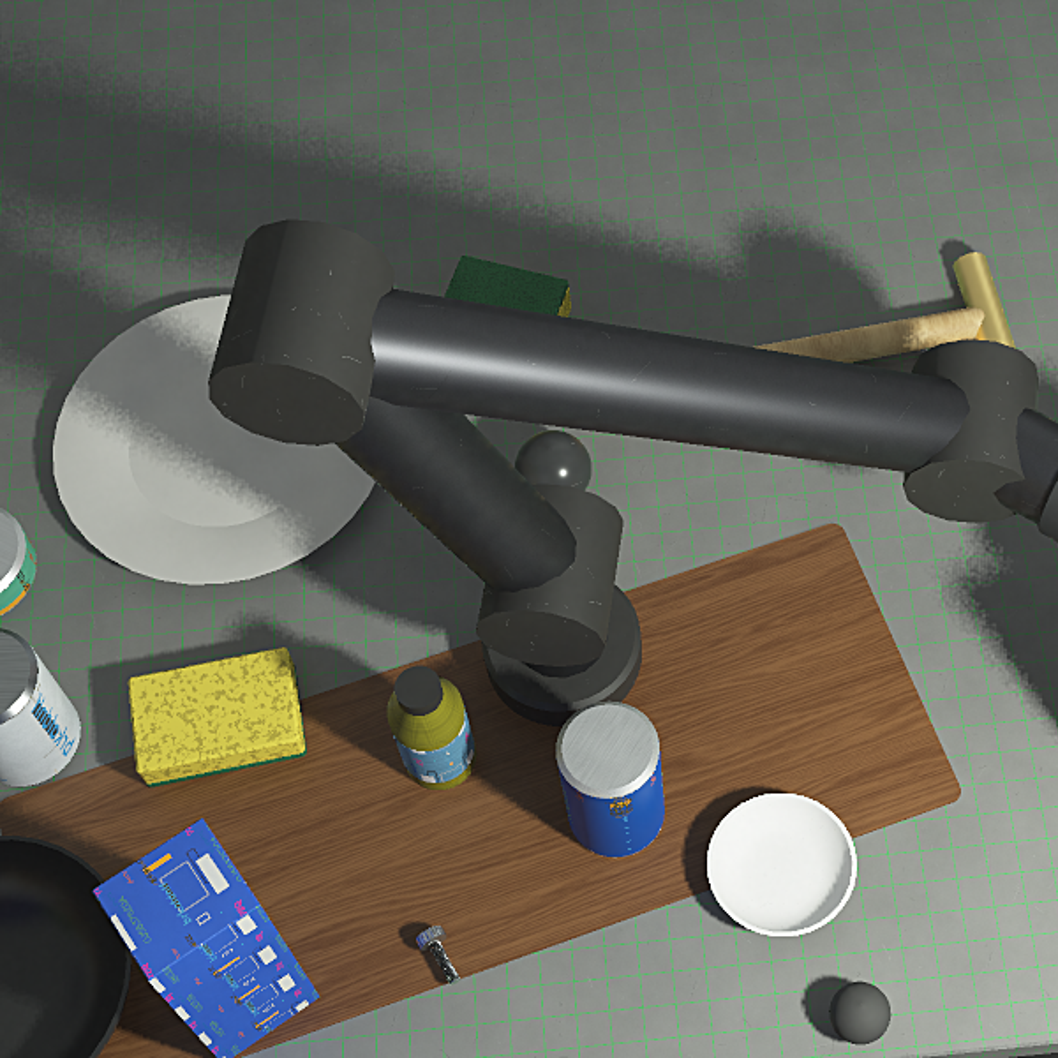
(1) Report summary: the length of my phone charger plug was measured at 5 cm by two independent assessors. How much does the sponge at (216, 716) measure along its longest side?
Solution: 11.5 cm.
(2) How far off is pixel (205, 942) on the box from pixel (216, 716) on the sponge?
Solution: 27.2 cm.
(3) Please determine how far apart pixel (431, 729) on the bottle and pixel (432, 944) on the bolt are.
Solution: 14.5 cm.
